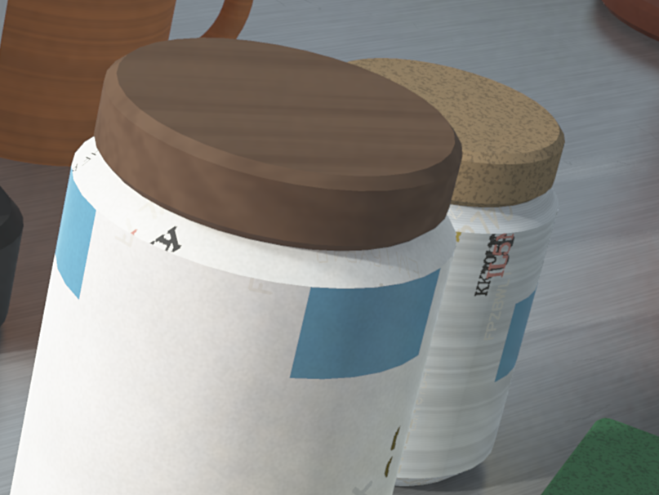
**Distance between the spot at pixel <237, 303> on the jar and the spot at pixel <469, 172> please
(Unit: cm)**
18.5

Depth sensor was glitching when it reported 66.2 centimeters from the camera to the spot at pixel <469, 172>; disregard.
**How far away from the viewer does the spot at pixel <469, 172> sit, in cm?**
62

